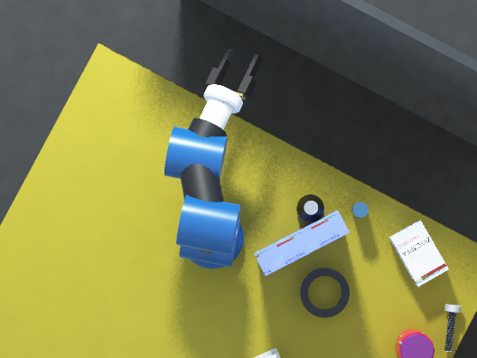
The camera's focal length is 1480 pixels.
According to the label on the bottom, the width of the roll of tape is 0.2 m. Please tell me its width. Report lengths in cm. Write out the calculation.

Real size ≈ 20.0 cm (given)
There's nothing to calculate: the width is 20.0 cm.
